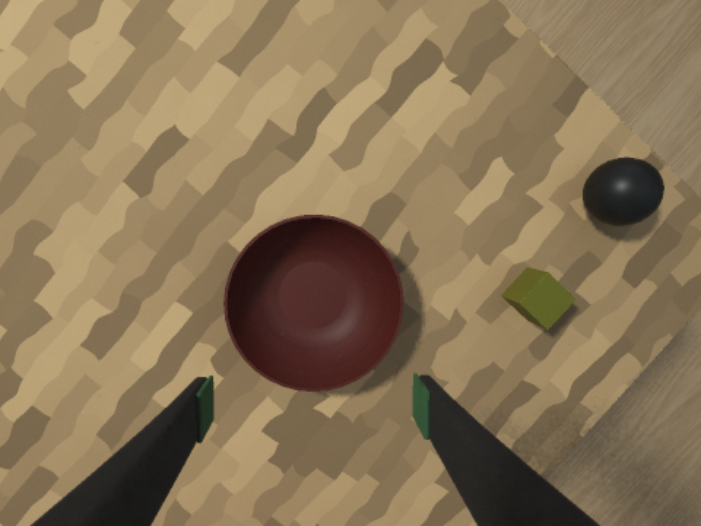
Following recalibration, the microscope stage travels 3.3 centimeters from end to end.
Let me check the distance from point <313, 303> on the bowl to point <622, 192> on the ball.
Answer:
roughly 30.9 centimeters
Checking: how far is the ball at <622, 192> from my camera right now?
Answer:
roughly 42.1 centimeters
